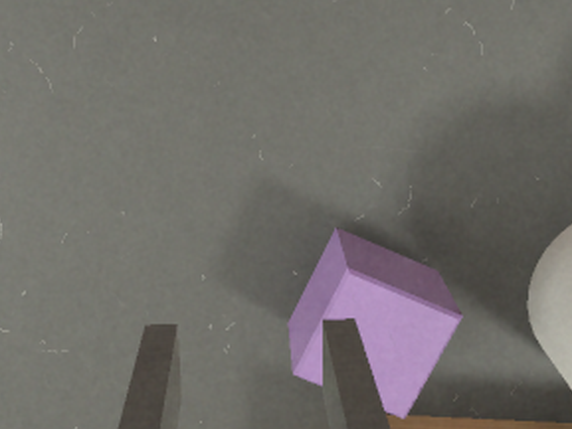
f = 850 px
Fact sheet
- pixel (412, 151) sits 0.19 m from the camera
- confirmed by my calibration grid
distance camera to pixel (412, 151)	0.19 m
